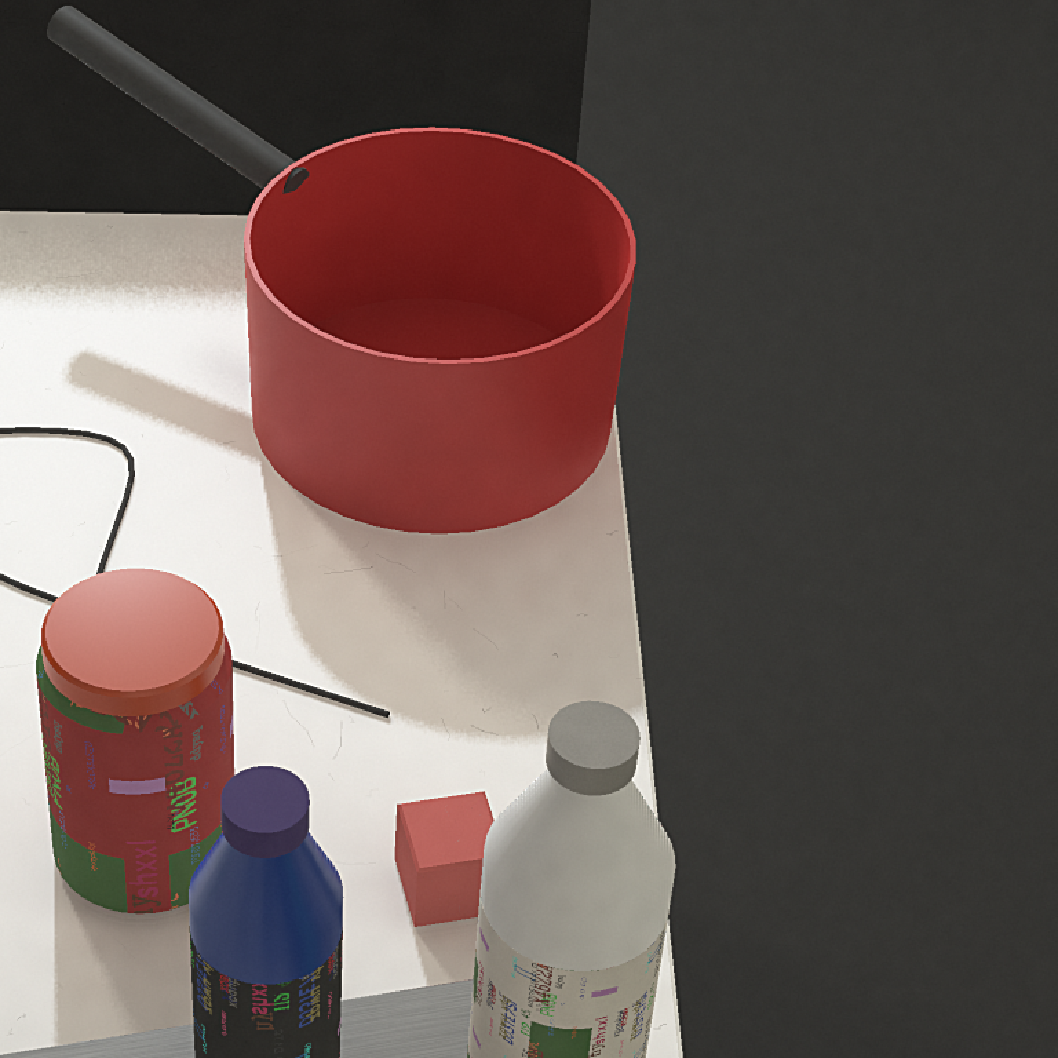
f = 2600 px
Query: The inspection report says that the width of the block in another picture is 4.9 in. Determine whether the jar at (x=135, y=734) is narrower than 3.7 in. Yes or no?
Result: Yes
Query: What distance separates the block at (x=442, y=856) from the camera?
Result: ~44.2 in
